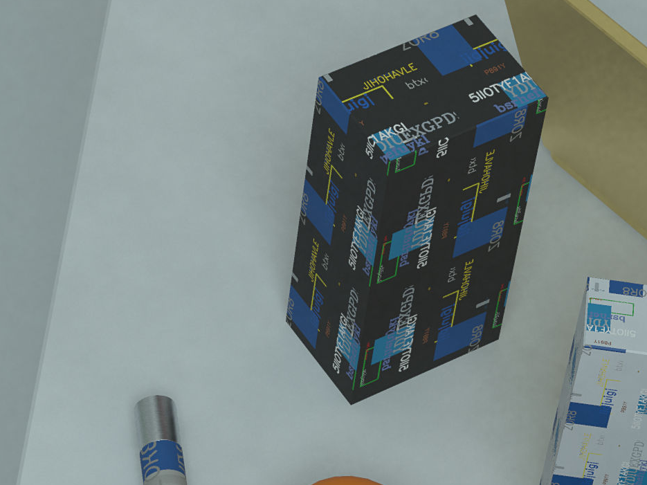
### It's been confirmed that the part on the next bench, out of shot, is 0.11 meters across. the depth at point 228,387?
1.79 meters.

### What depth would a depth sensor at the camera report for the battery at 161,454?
It's about 1.73 meters away.

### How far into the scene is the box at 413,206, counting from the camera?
Looks like 1.69 meters.

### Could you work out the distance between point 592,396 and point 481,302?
Roughly 0.18 meters in a straight line.

